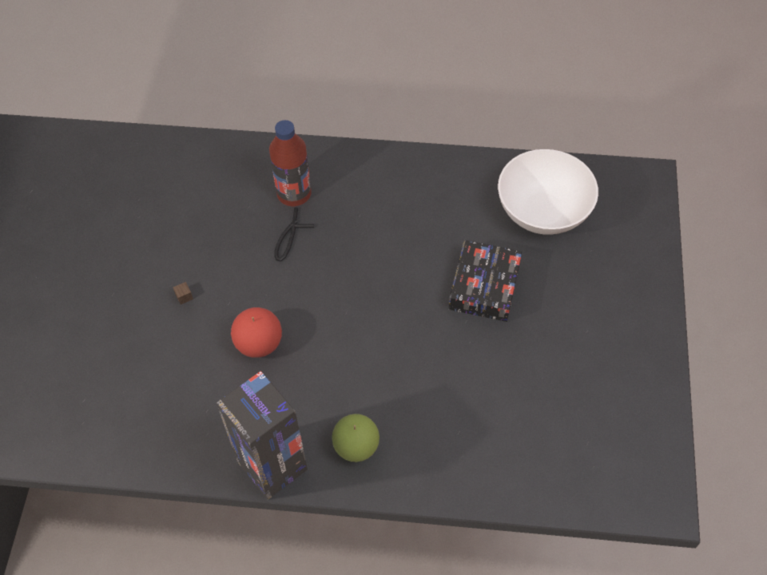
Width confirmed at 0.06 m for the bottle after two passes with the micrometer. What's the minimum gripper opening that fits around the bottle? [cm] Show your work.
True size ≈ 6.0 cm, as given
There's nothing to calculate: the width is 6.0 cm.
